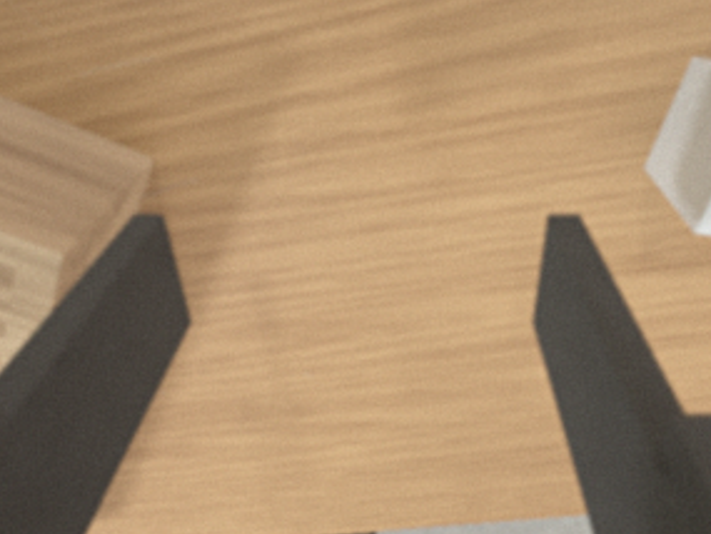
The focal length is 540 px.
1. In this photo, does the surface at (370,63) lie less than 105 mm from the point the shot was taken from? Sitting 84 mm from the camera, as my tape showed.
yep
